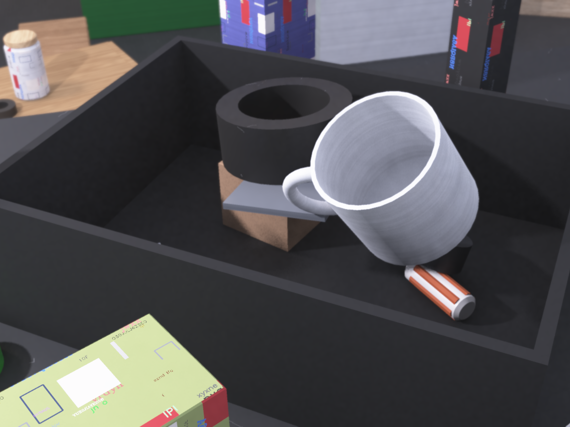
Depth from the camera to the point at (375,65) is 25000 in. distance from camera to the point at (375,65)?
25000 in can't be right. It looks like about 110.8 in.

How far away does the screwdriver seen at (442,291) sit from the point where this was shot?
Somewhere near 23.4 in.

